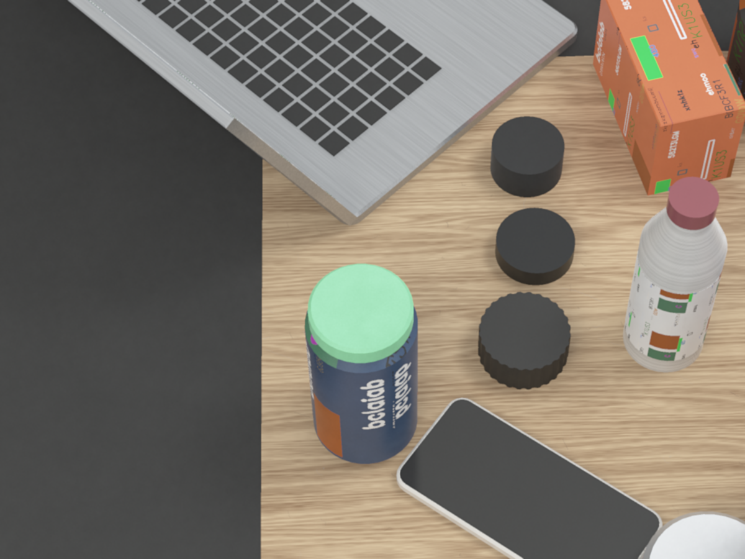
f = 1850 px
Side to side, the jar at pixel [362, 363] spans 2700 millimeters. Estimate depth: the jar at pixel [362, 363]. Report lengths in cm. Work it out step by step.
2700 millimeters can't be right, so I'll go by the picture.
Physical span ≈ 6.6 cm
Edge pixels: (308, 363), (417, 363)
Span in pixels = 417 − 308 = 109 px
Depth = focal length × physical span ÷ span in pixels = 1850 × 6.6 ÷ 109 = 112.0 cm
